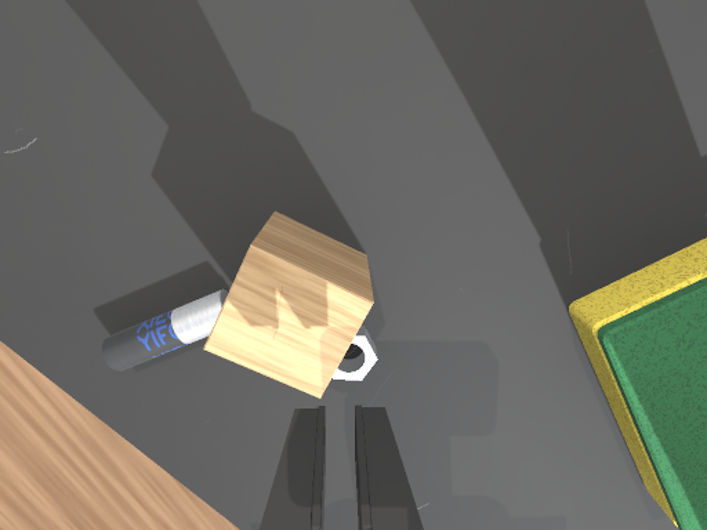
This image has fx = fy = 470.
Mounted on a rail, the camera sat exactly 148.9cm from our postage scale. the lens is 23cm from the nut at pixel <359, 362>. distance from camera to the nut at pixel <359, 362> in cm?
23cm.
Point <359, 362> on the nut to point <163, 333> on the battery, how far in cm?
Roughly 9.2cm.
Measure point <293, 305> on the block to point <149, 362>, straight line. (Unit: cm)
Roughly 11.4cm.
